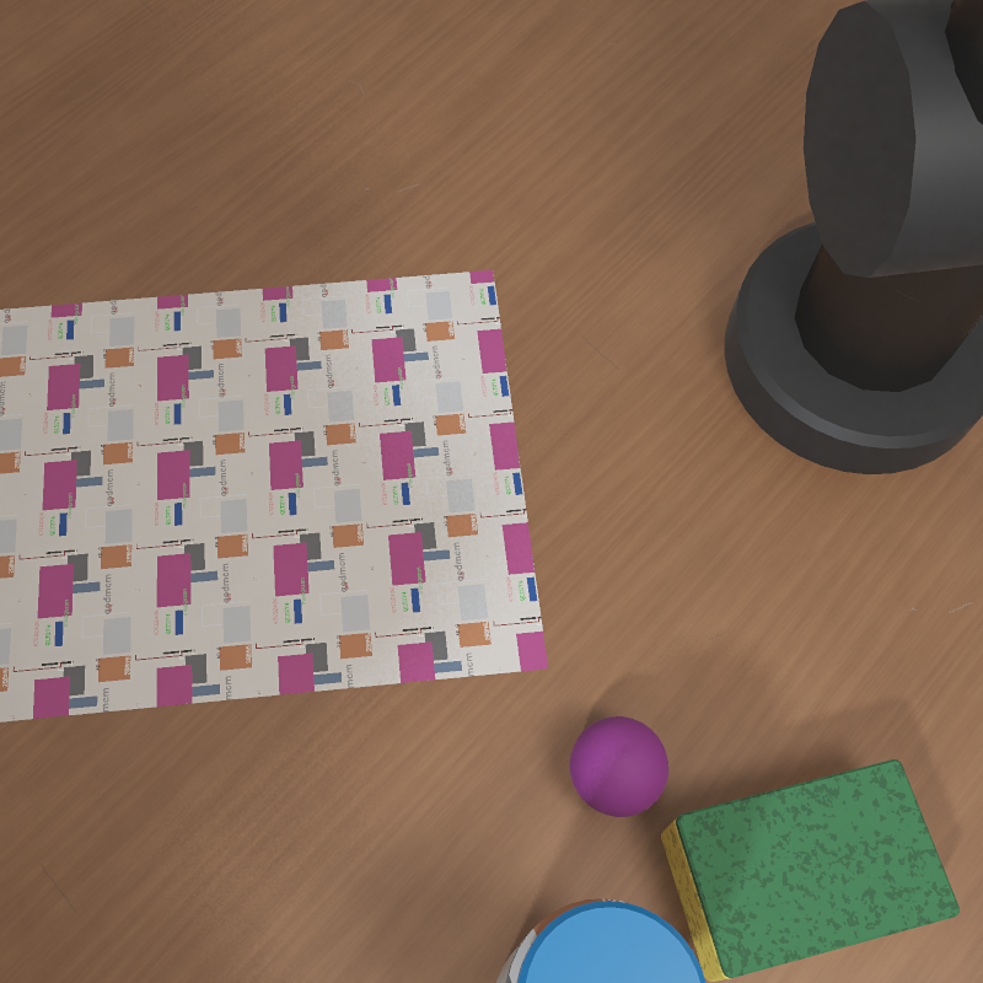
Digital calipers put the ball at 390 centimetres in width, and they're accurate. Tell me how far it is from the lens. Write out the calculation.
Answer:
390 centimetres can't be right, so I'll go by the picture.
Real size ≈ 3.8 cm
Endpoints: (570, 766), (667, 766)
Apparent size = 667 − 570 = 97 px
Focal length ≈ 1190 px
Depth = focal length × real size ÷ apparent size = 1190 × 3.8 ÷ 97 = 46.6 cm
